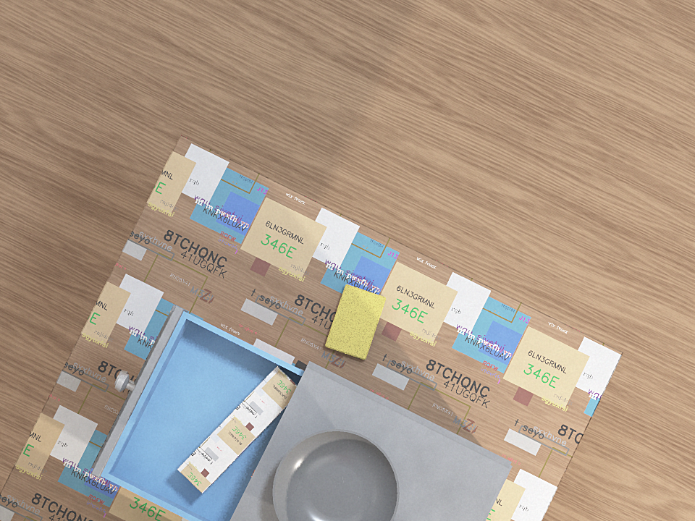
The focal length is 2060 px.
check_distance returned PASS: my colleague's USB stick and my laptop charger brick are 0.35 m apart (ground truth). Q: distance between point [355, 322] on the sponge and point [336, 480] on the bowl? 0.51 m
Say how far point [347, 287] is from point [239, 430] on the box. Estimated: 0.48 m.
